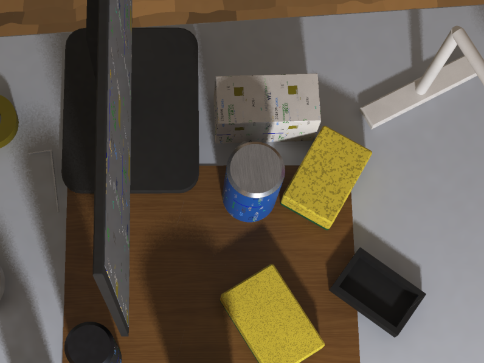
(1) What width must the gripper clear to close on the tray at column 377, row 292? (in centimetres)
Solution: 6.4 cm
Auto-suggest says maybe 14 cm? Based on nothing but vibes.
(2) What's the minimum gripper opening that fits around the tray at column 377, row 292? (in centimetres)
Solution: 6.4 cm
